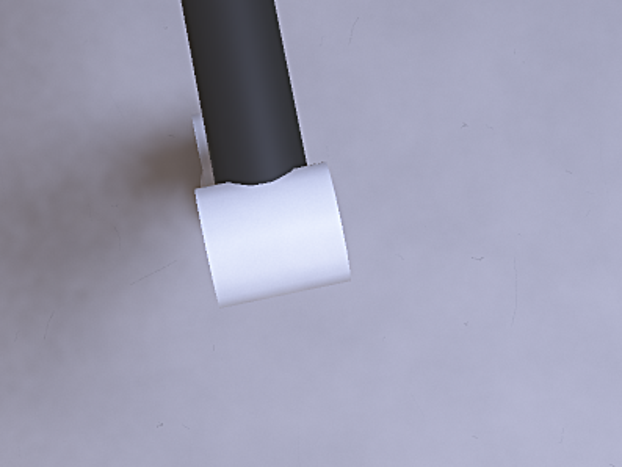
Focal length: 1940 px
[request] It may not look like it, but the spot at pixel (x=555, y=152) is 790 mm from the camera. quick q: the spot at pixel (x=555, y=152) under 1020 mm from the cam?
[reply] Yes
